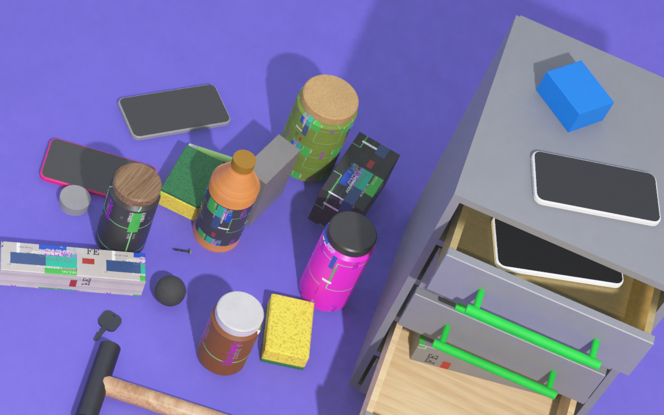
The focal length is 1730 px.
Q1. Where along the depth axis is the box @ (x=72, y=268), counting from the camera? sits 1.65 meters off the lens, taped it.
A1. 1.65 meters

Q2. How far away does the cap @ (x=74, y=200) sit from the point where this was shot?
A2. 1.72 meters

